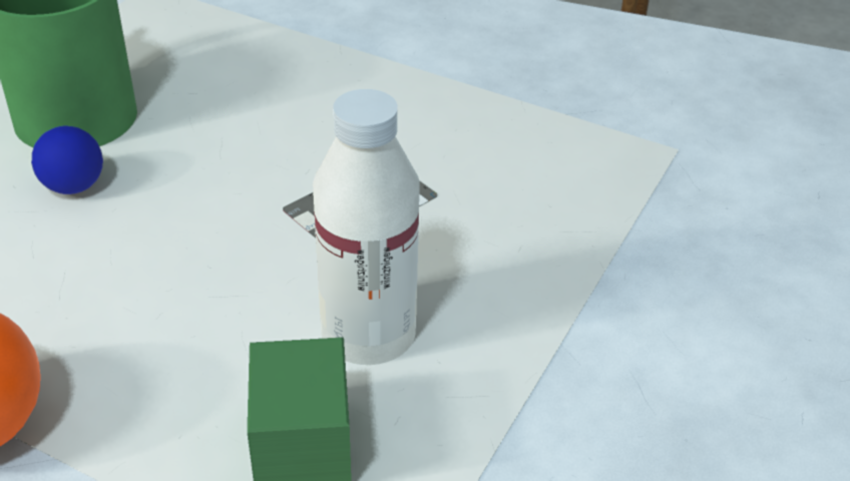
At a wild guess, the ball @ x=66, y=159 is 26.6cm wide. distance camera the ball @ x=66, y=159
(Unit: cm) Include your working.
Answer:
Real size ~ 4.1 cm
Endpoints: (42, 184), (91, 135)
Apparent size = sqrt((91 - 42)**2 + (184 - 135)**2) = 69 px
Focal length ~ 1080 px
Depth = focal length * real size / apparent size = 1080 * 4.1 / 69 = 64.2 cm
